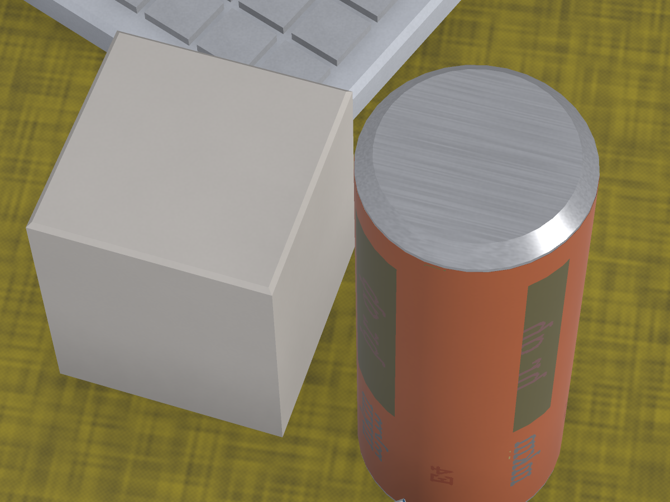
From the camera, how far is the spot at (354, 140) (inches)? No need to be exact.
27
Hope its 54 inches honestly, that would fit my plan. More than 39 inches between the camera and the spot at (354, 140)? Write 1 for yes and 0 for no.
0
